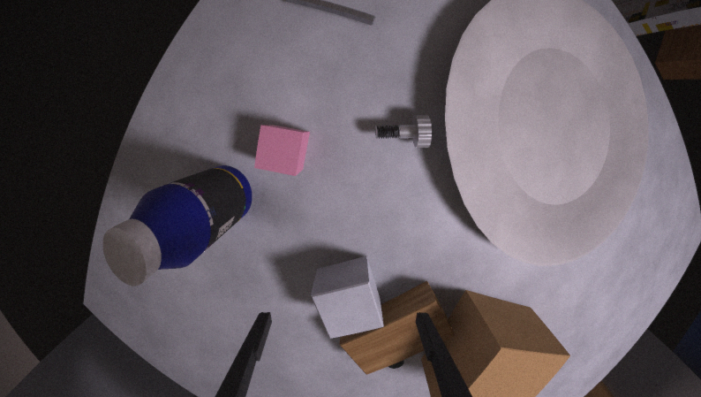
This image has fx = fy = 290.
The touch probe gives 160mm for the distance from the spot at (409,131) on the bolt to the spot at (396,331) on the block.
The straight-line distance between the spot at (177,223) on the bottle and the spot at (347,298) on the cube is 127mm.
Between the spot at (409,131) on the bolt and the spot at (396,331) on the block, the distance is 160mm.
